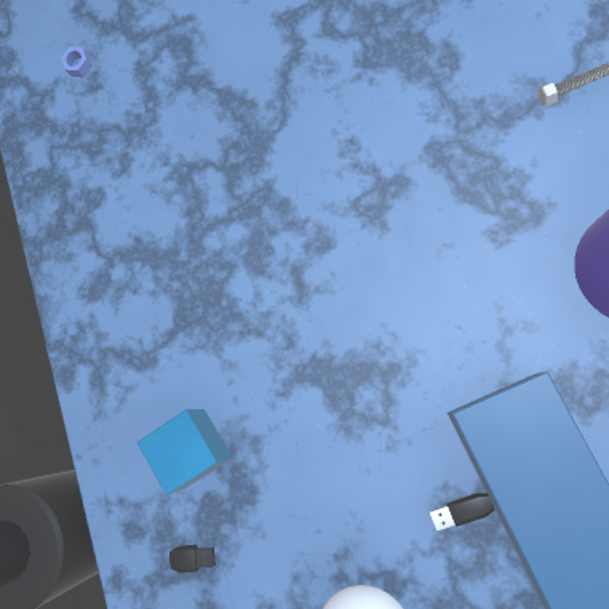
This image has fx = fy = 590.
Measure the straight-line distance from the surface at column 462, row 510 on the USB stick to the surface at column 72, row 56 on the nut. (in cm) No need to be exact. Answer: approx. 44 centimeters
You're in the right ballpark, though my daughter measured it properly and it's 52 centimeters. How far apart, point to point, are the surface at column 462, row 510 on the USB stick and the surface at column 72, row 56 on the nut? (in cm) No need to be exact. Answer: 52 centimeters
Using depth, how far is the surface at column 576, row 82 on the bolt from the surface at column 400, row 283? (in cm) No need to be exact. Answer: approx. 20 centimeters
